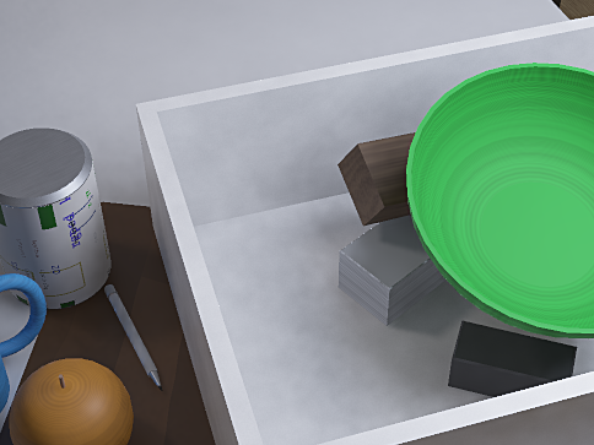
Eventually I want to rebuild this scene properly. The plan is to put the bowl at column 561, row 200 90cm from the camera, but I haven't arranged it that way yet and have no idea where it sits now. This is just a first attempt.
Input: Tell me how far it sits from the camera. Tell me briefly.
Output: Roughly 75.7cm.
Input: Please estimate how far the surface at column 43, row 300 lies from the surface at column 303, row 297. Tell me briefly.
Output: They're about 18cm apart.
